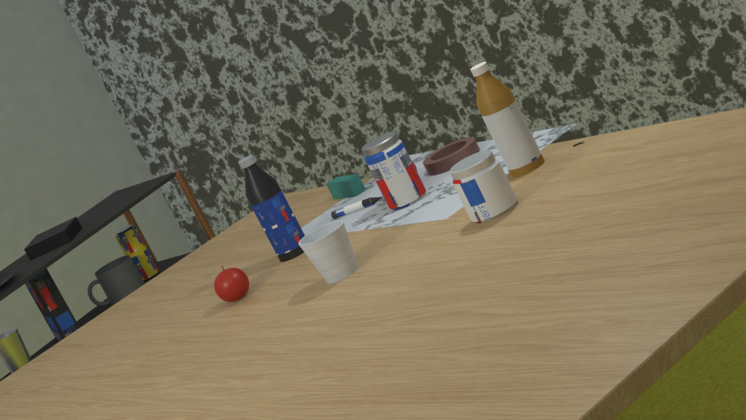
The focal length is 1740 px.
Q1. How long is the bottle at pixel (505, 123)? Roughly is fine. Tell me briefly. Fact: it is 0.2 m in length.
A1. 0.2 m.

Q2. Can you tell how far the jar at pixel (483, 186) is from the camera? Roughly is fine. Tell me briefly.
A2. 2.7 m from the camera.

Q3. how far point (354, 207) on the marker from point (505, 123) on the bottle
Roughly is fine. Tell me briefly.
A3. Straight line: 0.5 m.

